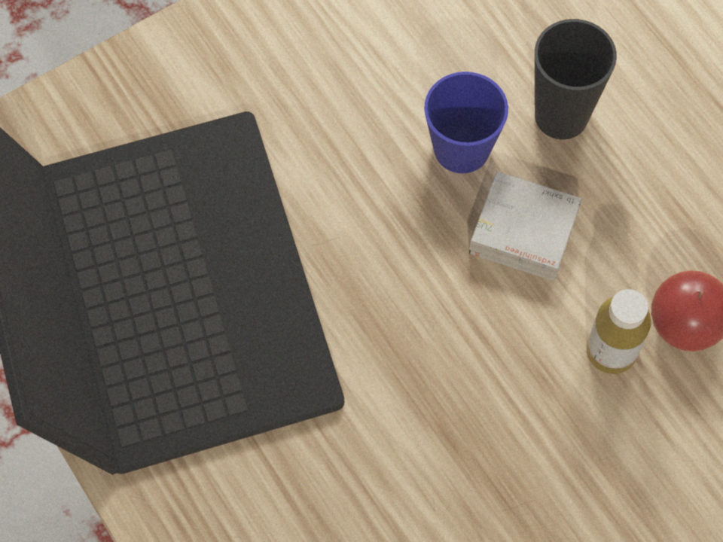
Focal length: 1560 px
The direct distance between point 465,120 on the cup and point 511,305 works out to 0.19m.
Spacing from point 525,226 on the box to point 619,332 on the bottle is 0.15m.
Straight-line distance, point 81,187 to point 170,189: 0.08m.
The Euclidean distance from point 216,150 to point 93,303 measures 0.18m.
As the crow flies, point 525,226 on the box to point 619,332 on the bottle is 0.15m.
